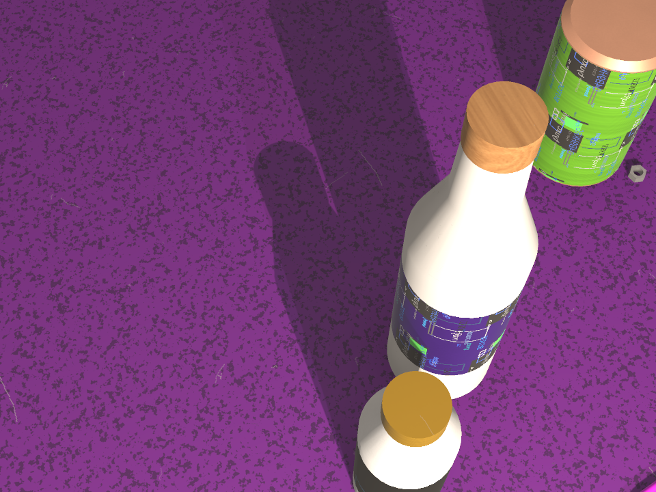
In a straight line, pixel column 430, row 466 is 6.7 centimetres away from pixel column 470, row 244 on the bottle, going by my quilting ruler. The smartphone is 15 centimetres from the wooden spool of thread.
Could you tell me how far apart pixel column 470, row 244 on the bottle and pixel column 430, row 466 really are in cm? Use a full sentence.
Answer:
The 3D distance between pixel column 470, row 244 on the bottle and pixel column 430, row 466 comes to 6.7 centimetres.
